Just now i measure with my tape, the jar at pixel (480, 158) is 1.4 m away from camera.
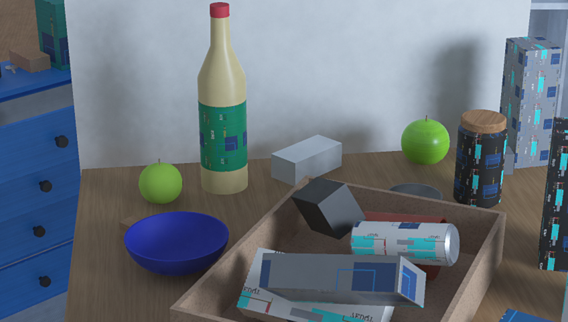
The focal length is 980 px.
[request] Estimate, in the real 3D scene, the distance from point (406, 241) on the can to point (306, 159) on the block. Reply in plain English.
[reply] I get 0.37 m.
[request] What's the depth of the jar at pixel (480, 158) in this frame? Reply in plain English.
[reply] That's 1.4 m.
